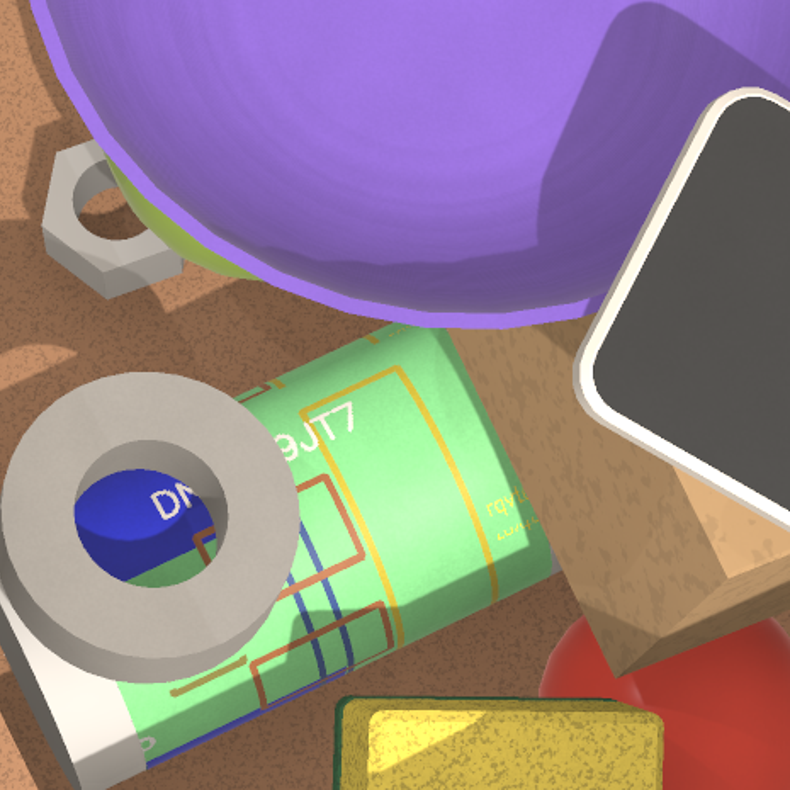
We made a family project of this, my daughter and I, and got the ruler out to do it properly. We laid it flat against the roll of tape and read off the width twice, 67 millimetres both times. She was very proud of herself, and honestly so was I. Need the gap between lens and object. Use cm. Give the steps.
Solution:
Real size ≈ 6.7 cm (given)
Opposite edges: (10, 460), (278, 593)
Size in the image = √((278 − 10)² + (593 − 460)²) = 299 px
Focal length ≈ 4380 px
Distance = focal length × real size / size in the image = 4380 × 6.7 / 299 = 98.1 cm
